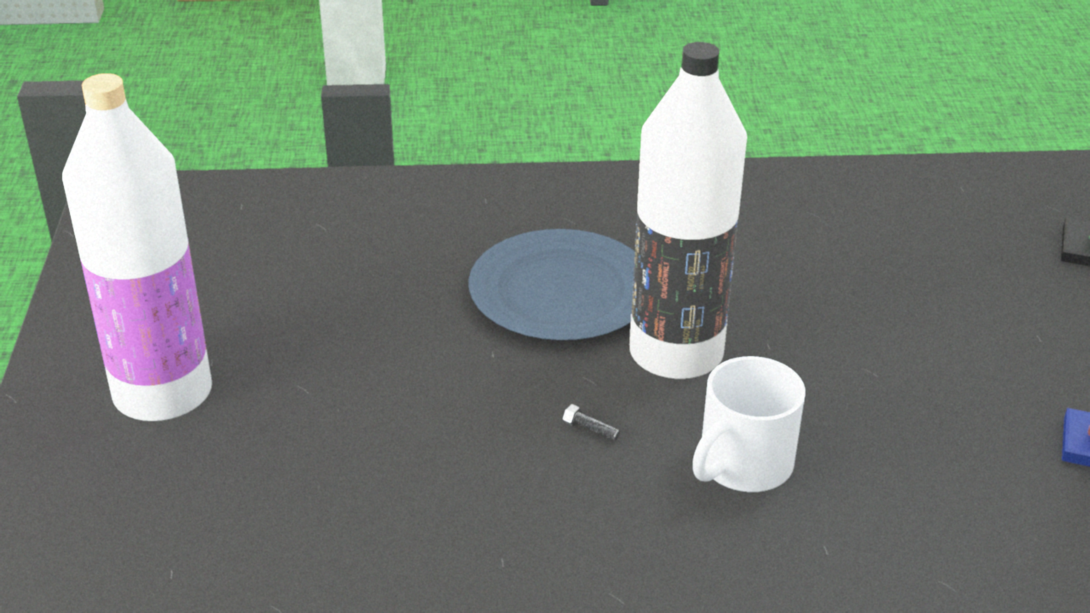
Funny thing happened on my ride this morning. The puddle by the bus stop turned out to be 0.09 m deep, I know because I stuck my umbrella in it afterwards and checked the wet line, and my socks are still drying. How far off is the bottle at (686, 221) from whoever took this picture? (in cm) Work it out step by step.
Physical size ~ 8.5 cm
Edge pixels: (638, 204), (737, 214)
Apparent size = sqrt((737 - 638)**2 + (214 - 204)**2) = 100 px
Focal length ~ 1470 px
Depth = focal length * physical size / apparent size = 1470 * 8.5 / 100 = 125.0 cm
